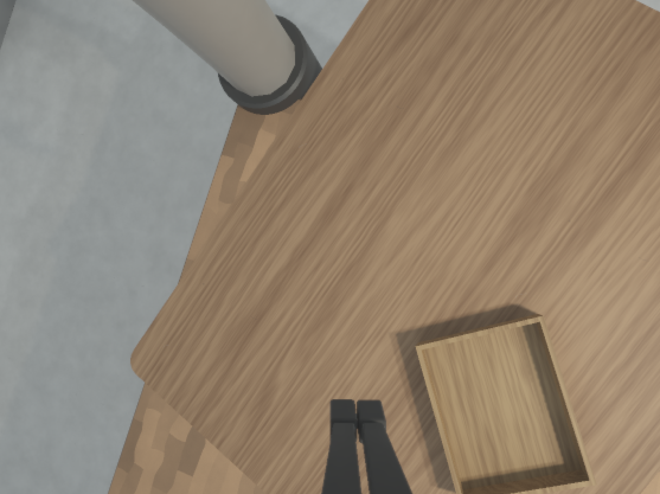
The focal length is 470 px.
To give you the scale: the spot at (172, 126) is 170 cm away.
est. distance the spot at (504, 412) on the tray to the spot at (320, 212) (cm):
29.6
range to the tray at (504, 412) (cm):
48.4
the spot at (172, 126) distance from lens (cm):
170
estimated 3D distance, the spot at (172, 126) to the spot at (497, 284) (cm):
148.8
